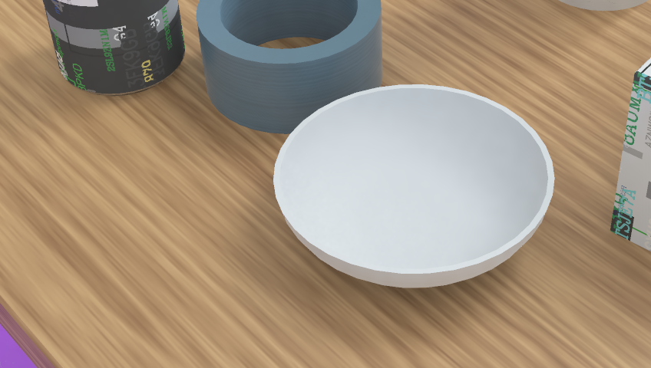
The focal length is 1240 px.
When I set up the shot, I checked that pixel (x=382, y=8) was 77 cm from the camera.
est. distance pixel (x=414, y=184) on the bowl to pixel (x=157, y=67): 17 cm.
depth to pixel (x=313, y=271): 61 cm.
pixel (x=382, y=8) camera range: 77 cm.
